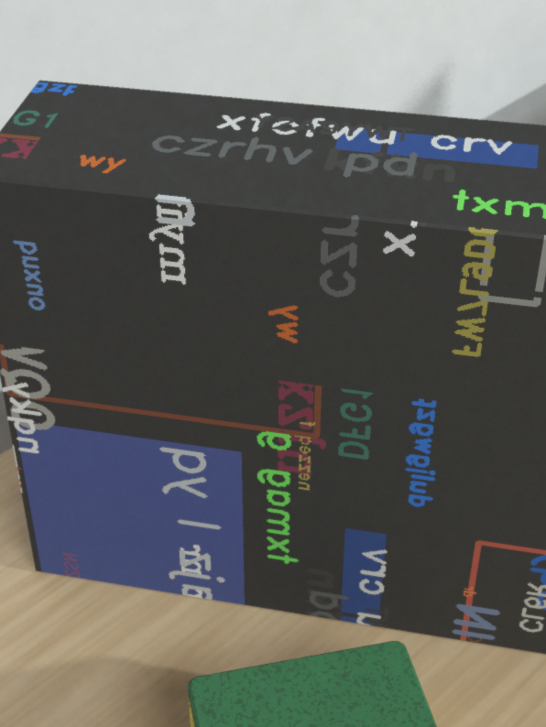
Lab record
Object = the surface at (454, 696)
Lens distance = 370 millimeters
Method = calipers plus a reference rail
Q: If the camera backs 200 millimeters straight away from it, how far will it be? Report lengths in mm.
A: 570 millimeters
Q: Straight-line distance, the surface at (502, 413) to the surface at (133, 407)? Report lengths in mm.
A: about 104 millimeters
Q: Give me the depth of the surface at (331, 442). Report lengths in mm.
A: about 344 millimeters
